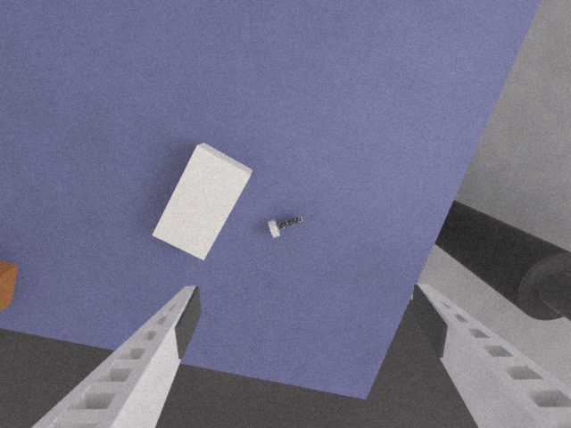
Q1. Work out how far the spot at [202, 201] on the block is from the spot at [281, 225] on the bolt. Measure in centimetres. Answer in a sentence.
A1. It comes to 8.8 cm.

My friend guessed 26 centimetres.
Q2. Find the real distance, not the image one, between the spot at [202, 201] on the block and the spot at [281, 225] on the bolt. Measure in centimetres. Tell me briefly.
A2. Just about 8.8 cm.

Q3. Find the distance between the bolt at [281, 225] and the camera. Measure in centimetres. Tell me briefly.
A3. About 35.1 cm from the camera.

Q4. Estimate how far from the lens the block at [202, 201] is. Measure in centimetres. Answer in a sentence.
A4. That's 31.8 cm.

